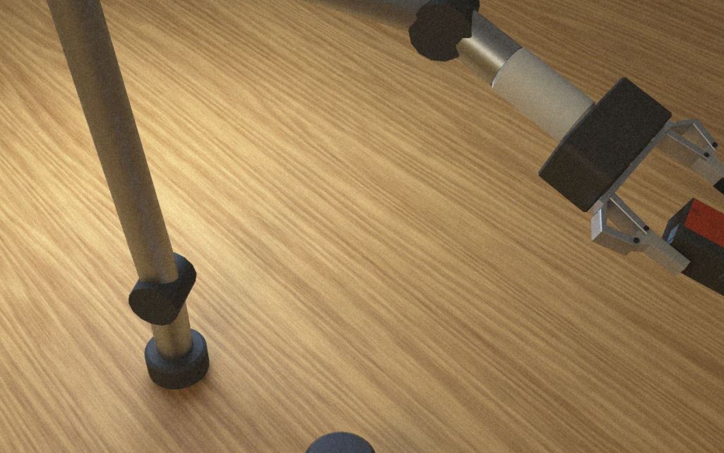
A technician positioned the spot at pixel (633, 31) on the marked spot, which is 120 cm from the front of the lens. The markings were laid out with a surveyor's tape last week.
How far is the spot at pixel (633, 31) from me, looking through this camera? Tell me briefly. The distance between the lens and the spot at pixel (633, 31) is 120 cm.
